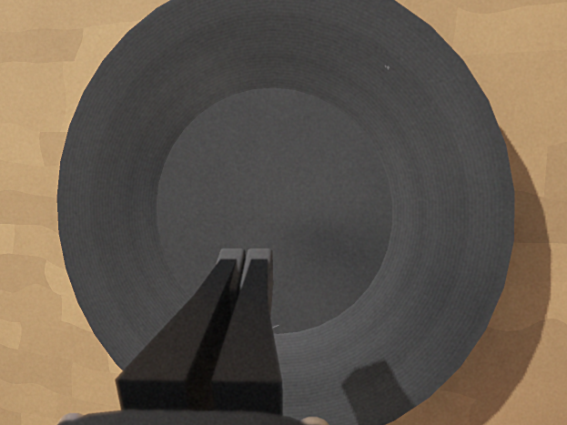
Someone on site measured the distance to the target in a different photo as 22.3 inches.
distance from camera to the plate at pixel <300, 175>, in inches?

7 inches.

